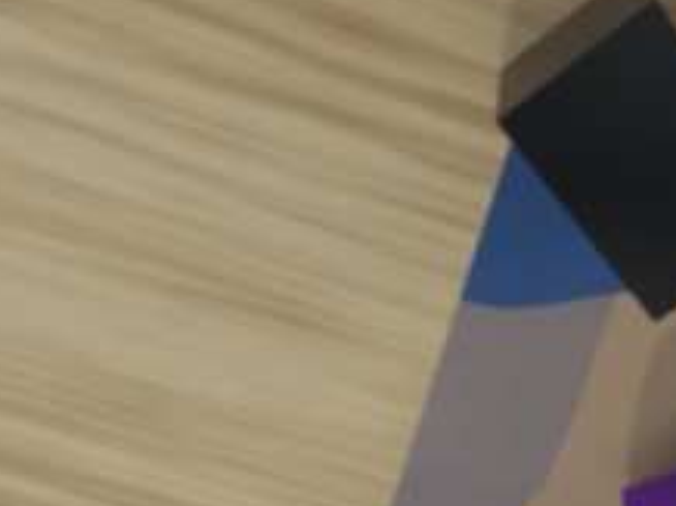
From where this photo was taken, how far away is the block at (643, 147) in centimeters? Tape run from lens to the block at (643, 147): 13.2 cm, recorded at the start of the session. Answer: 13.2
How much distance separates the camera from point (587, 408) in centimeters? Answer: 18.2
